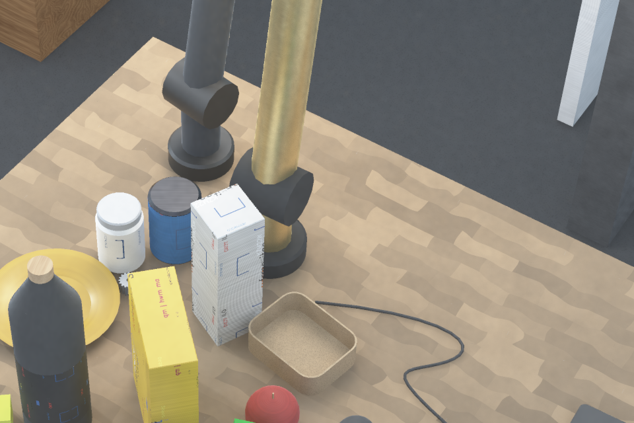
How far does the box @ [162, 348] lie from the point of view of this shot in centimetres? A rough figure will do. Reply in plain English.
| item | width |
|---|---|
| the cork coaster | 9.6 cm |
Seen from the camera, the box @ [162, 348] lies at a depth of 203 cm.

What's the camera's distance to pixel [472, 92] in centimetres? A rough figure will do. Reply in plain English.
Pixel [472, 92] sits 368 cm from the camera.

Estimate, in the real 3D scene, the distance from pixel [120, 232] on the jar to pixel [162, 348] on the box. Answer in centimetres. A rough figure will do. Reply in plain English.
From pixel [120, 232] on the jar to pixel [162, 348] on the box it is 33 cm.

